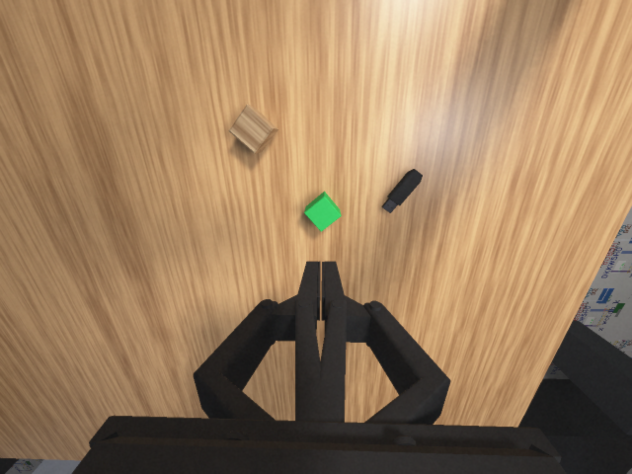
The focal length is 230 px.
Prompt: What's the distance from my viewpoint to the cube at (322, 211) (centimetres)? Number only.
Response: 23.6

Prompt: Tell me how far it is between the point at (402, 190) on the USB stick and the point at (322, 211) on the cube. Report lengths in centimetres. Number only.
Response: 8.7

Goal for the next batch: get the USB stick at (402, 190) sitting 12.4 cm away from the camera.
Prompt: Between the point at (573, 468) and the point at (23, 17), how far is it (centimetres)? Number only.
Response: 209.1

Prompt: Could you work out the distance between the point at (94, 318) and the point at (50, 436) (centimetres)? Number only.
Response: 35.9

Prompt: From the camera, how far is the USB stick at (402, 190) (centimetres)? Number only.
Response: 24.3

